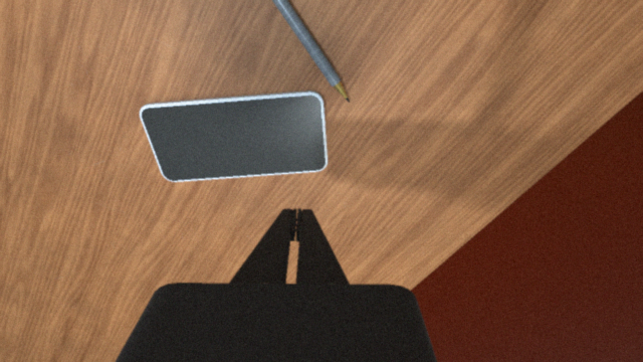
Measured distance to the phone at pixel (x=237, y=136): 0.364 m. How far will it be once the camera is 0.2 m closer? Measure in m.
0.164 m
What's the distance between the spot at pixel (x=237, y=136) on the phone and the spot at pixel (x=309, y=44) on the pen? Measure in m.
0.125 m
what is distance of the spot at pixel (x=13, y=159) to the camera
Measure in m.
0.386 m
